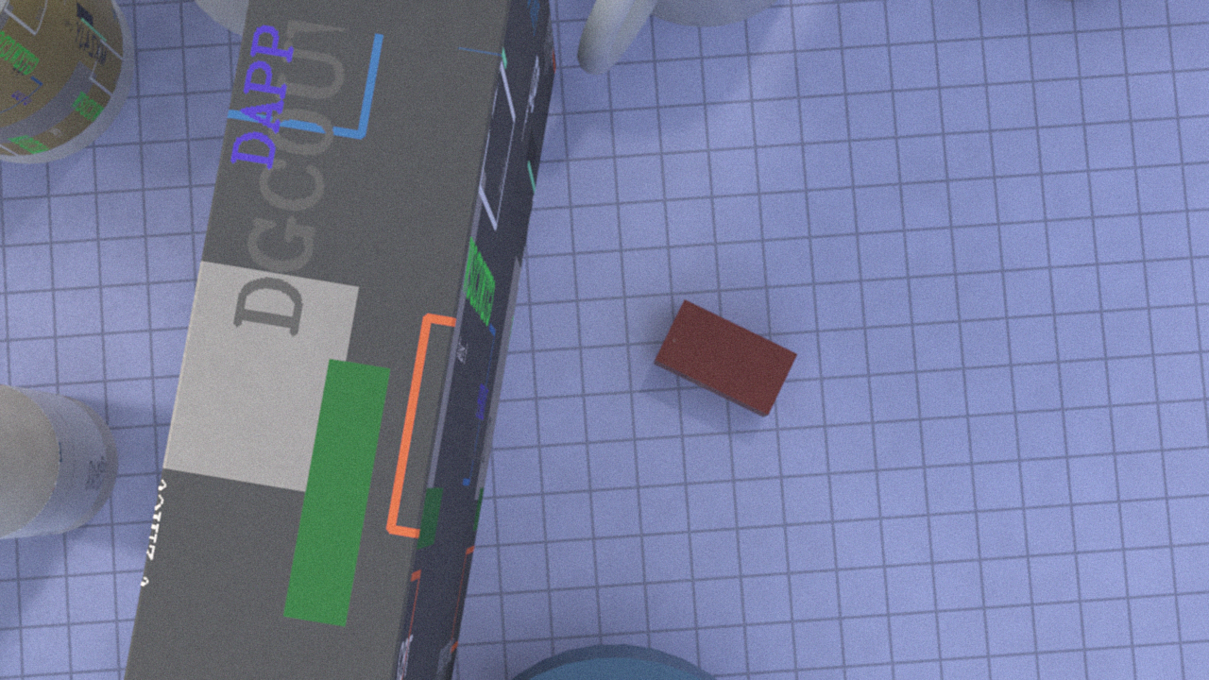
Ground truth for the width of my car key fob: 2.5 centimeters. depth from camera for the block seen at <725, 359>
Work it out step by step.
Physical size ≈ 4.0 cm
Endpoints: (669, 331), (781, 386)
Size in pixels = sqrt((781 - 669)^2 + (386 - 331)^2) = 125 px
Focal length ≈ 1830 px
Depth = focal length * physical size / size in pixels = 1830 * 4.0 / 125 = 58.6 cm
